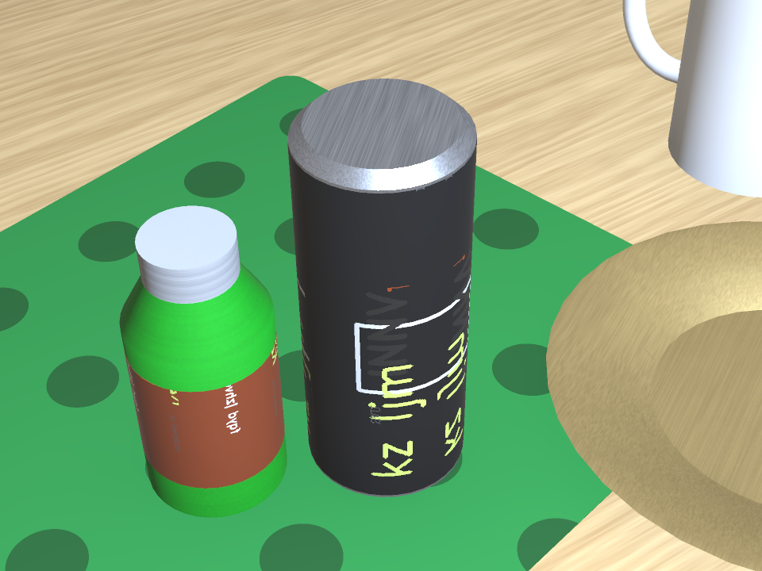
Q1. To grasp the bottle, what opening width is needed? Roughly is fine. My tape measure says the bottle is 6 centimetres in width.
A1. 6 centimetres

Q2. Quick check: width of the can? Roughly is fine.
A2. 7 centimetres

